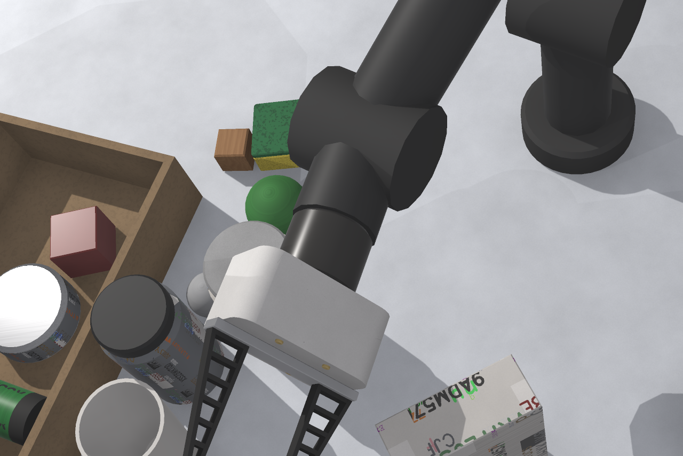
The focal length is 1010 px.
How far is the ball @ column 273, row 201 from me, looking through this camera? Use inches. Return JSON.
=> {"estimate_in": 33.8}
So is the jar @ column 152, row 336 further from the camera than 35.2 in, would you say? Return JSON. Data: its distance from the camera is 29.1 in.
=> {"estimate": false}
